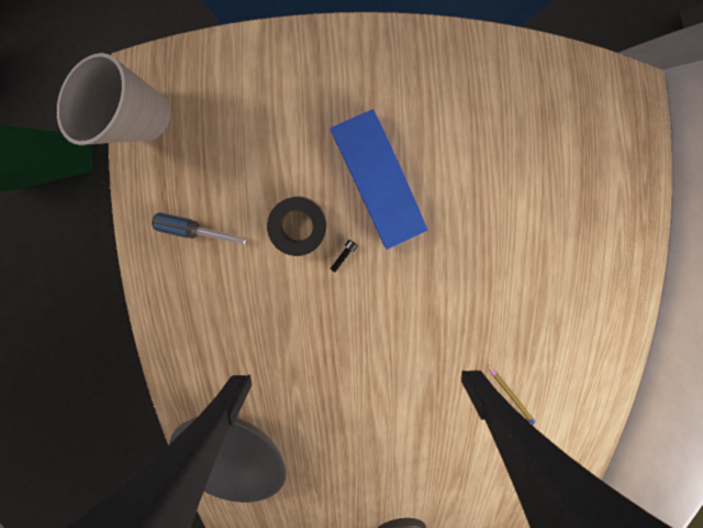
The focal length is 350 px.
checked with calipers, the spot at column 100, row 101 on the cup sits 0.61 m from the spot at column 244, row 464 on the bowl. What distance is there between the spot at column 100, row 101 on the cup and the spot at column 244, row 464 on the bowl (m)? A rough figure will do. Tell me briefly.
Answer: 0.61 m
